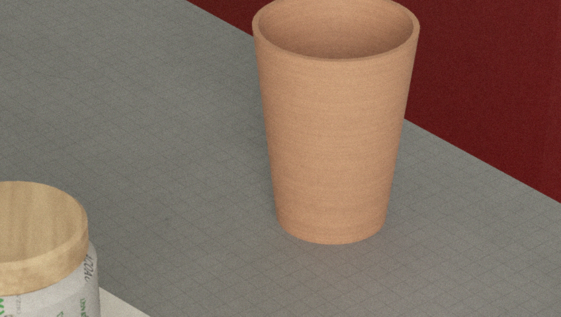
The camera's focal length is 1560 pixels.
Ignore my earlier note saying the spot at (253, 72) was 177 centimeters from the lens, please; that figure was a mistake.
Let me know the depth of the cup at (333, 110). 73.1 centimeters
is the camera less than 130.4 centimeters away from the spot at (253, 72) yes
